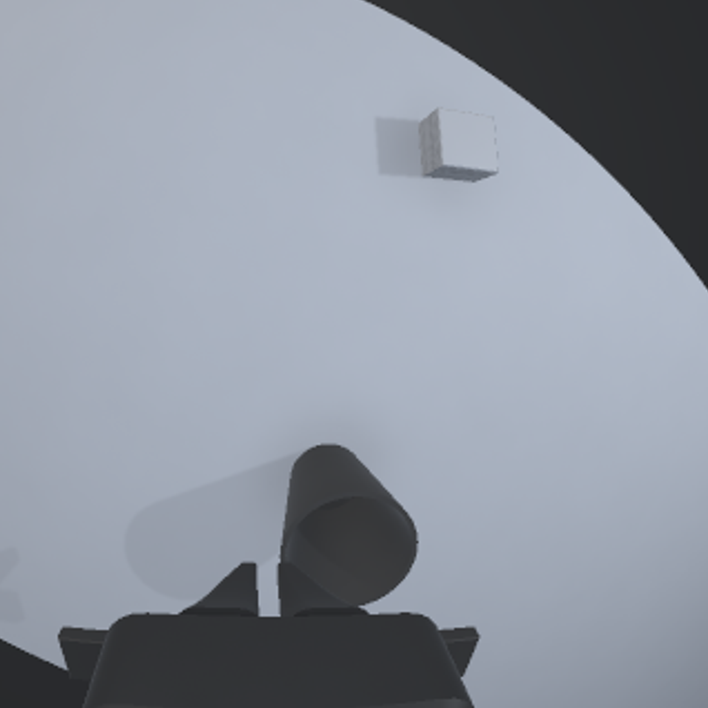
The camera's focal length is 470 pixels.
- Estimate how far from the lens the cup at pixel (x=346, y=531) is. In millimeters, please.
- 299 mm.
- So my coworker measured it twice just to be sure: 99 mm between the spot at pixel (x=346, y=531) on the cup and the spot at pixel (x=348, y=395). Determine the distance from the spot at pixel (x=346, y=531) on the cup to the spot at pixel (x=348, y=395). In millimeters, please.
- 99 mm.
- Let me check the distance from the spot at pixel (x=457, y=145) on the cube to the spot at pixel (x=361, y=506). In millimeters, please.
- 262 mm.
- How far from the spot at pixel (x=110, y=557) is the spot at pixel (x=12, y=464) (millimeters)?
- 117 mm.
